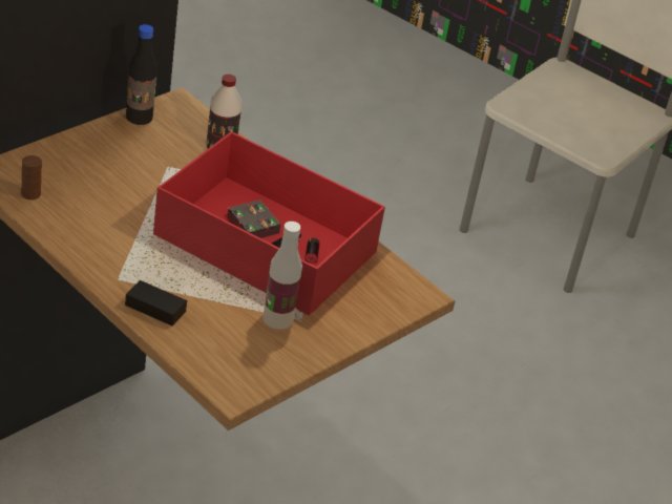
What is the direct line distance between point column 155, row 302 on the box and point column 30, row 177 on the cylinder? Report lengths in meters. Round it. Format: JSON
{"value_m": 0.4}
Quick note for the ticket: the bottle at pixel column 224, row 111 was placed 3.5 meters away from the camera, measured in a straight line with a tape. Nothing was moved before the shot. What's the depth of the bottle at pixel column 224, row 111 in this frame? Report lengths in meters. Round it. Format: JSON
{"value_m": 3.5}
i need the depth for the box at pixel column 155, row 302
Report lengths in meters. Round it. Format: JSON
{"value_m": 3.2}
